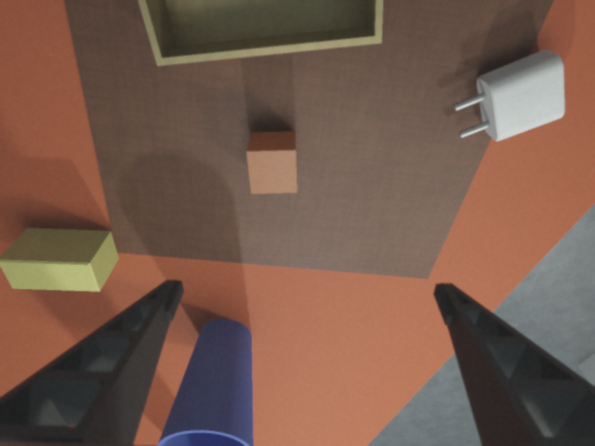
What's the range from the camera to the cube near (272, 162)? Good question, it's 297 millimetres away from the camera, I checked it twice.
297 millimetres

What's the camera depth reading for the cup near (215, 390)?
approx. 380 millimetres

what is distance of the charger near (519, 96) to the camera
approx. 277 millimetres

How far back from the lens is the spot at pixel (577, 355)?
approx. 1830 millimetres

